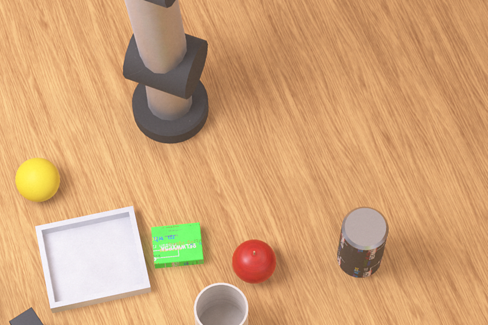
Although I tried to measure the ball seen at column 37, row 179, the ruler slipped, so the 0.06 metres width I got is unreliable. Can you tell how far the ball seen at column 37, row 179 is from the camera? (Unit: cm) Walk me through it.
True span ≈ 6.5 cm
Edges: (15, 179), (59, 179)
Span in pixels = 59 − 15 = 44 px
Focal length ≈ 1450 px
Depth = focal length × true span / span in pixels = 1450 × 6.5 / 44 = 214.2 cm
